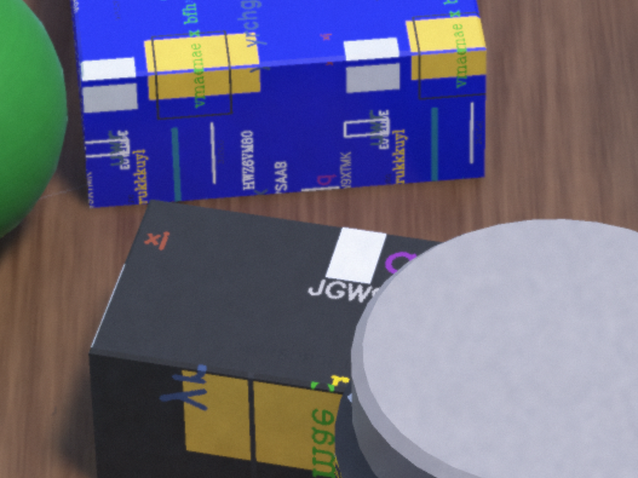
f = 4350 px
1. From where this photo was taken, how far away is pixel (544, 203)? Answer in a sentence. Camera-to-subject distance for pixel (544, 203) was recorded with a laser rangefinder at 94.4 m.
Roughly 94.4 centimeters. The 94.4 m figure must have the wrong number or unit.
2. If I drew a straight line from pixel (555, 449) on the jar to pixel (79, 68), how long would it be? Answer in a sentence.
I'd say 24.7 centimeters.
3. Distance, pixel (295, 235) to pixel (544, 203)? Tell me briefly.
8.3 centimeters
